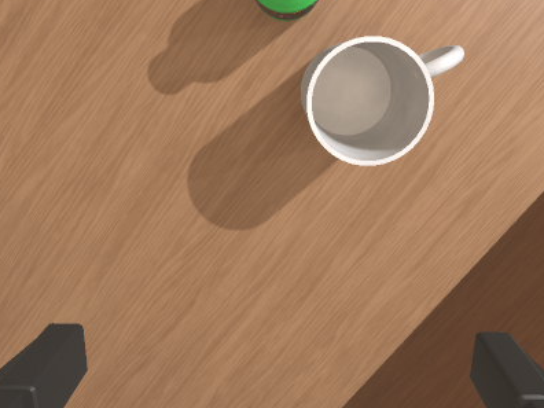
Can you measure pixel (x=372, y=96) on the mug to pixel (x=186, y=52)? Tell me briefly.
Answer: ~153 millimetres
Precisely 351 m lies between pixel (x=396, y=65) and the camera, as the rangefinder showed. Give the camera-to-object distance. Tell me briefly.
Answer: That 351 m doesn't fit this picture. I'd estimate 351 millimetres.
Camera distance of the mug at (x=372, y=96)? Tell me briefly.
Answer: The mug at (x=372, y=96) sits about 404 millimetres away.
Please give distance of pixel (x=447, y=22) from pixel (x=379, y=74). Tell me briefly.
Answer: About 66 millimetres, straight-line.
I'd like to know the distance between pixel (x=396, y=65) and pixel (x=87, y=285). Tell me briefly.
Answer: Roughly 323 millimetres.
